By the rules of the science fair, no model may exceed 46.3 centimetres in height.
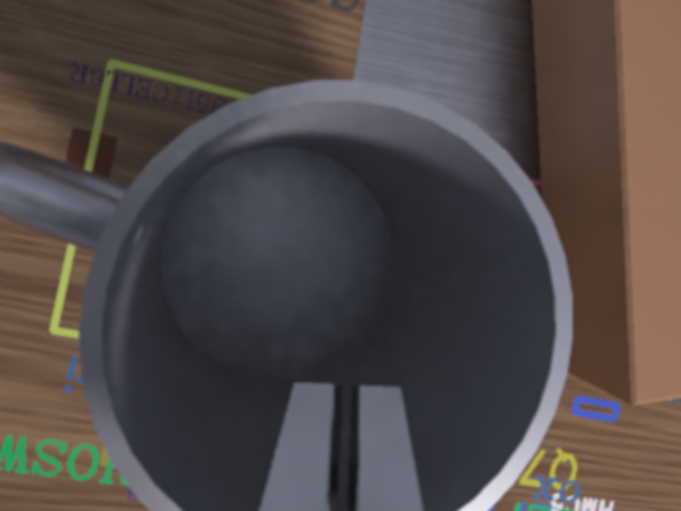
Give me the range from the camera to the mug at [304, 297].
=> It's 19.6 centimetres away.
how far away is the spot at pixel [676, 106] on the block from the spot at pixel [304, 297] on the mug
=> roughly 11.7 centimetres
